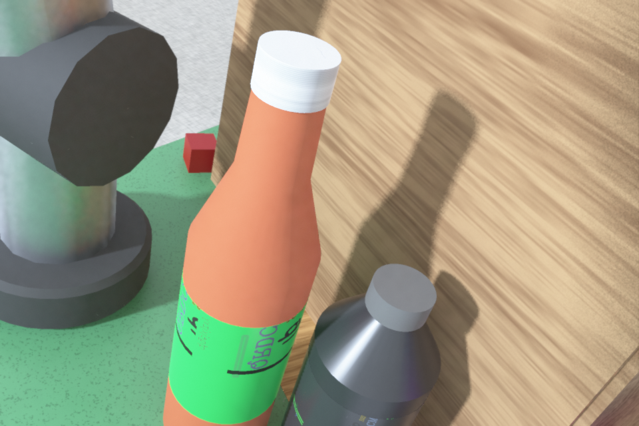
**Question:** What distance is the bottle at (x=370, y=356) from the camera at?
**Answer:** about 27 cm

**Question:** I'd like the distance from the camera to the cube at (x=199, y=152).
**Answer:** about 52 cm

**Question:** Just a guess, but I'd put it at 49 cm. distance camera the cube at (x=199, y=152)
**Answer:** about 52 cm

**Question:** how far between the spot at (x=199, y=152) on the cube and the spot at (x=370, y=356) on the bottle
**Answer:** about 30 cm

